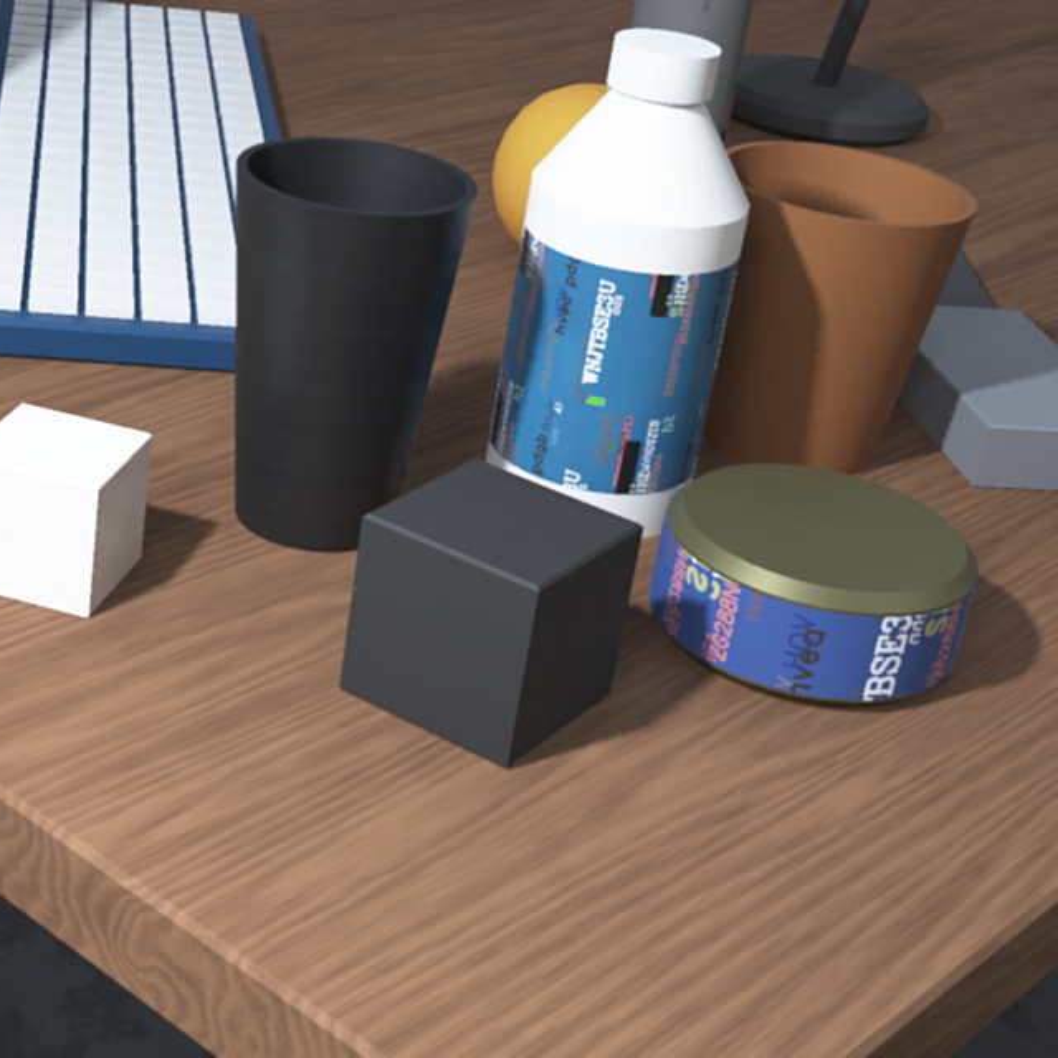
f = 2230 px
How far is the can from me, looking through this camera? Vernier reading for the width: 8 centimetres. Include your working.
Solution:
True span = 8.0 cm (given)
Edge pixels: (658, 547), (964, 623)
Span in pixels = √((964 - 658)² + (623 - 547)²) = 315 px
Depth = focal length · true span / span in pixels = 2230 · 8.0 / 315 = 56.6 cm
